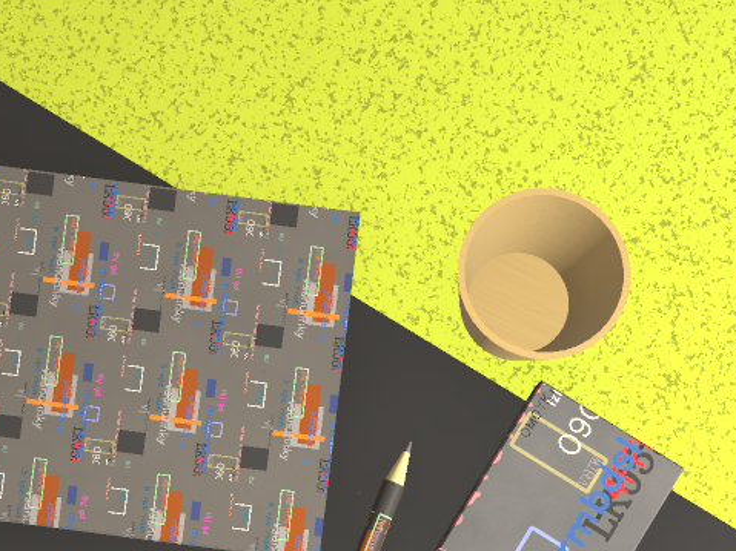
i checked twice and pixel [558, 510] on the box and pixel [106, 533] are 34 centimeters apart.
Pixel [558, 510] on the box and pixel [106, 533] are 34 centimeters apart.
